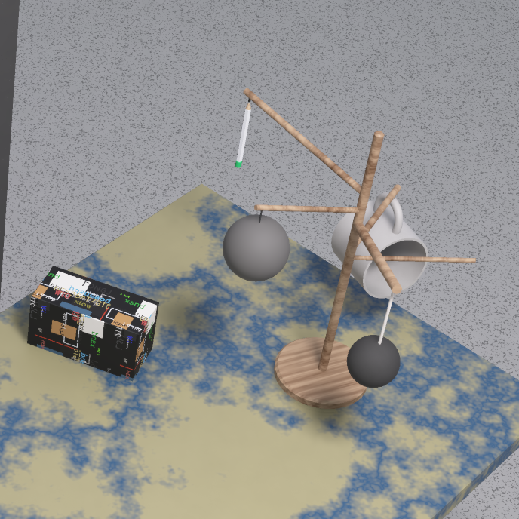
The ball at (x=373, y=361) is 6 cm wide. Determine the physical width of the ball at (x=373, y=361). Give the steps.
Physical span = 6.0 cm (as stated)
No estimate is needed, so the answer is 6.0 cm.
